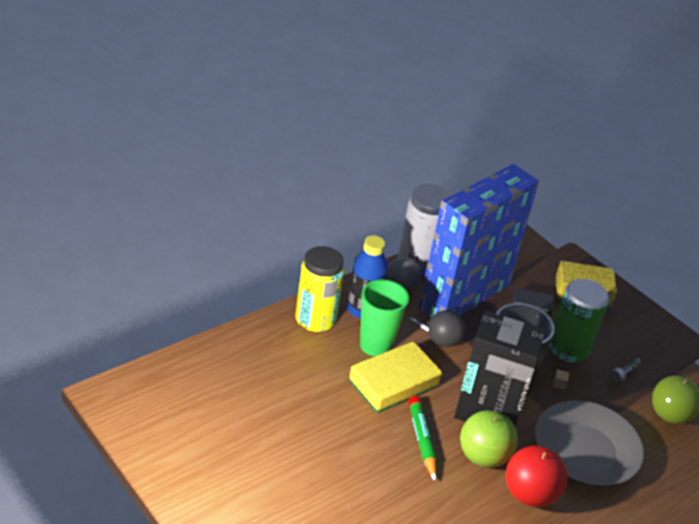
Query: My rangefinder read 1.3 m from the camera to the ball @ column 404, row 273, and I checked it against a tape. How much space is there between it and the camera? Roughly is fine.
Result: 1.3 m.
